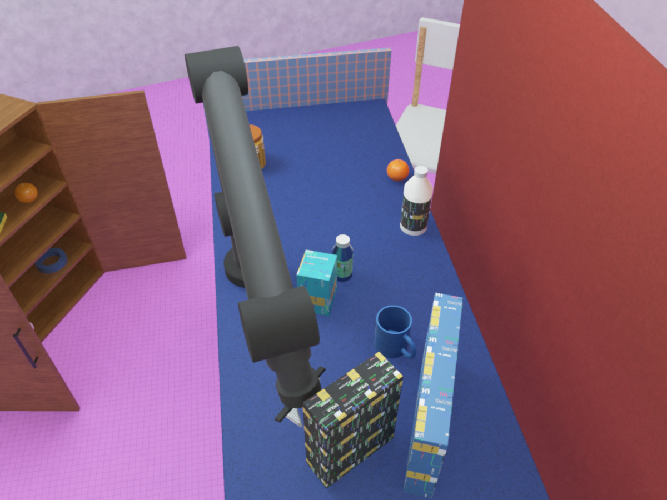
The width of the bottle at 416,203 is 6.5 centimetres.
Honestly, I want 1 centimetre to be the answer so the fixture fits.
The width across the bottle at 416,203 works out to 6.5 centimetres.
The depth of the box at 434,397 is 97 centimetres.
